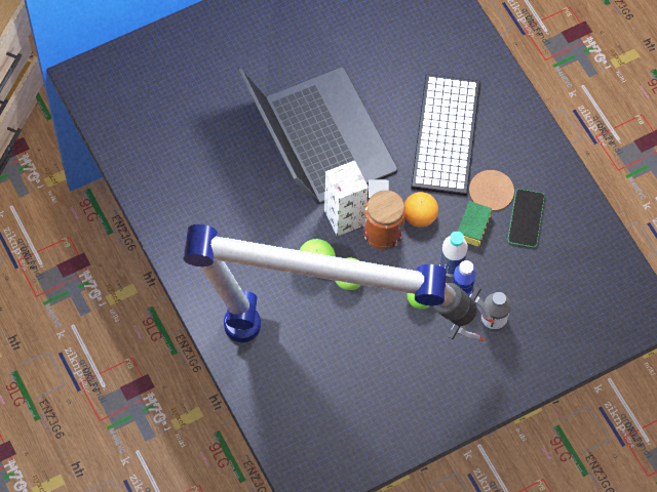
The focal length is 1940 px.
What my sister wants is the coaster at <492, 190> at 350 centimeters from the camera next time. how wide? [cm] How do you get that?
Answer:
Distance ≈ 448.0 cm
Opposite edges: (473, 180), (512, 198)
Size in pixels = √((512 − 473)² + (198 − 180)²) = 43 px
Physical size = distance × size in pixels ÷ focal length = 448.0 × 43 ÷ 1940 = 9.9 cm
